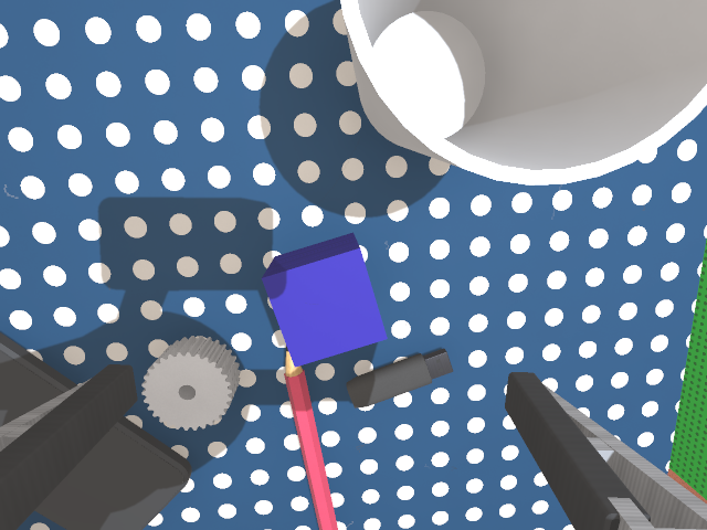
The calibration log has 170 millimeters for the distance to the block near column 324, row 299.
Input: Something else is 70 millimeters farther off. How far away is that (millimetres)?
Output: That comes to 240 millimeters.
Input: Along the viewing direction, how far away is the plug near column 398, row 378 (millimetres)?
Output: The plug near column 398, row 378 is at a depth of 219 millimeters.
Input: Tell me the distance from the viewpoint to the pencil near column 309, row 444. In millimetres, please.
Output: Measured from the camera, the pencil near column 309, row 444 is 225 millimeters away.
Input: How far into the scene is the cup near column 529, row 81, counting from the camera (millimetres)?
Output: In camera coordinates, the cup near column 529, row 81 has a depth of 156 millimeters.
